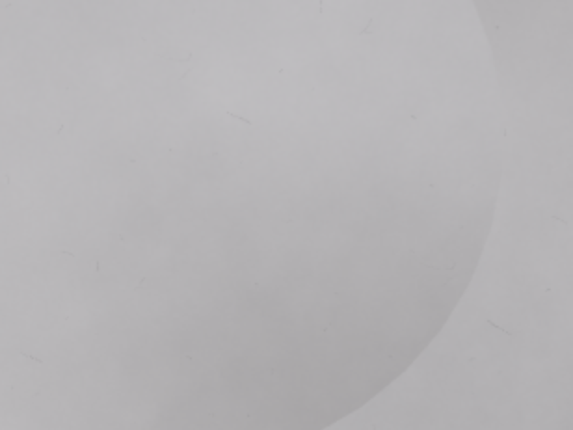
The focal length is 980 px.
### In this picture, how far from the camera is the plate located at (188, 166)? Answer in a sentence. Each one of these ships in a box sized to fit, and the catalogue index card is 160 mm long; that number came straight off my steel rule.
Along the camera's viewing axis, the plate located at (188, 166) is 146 mm out.

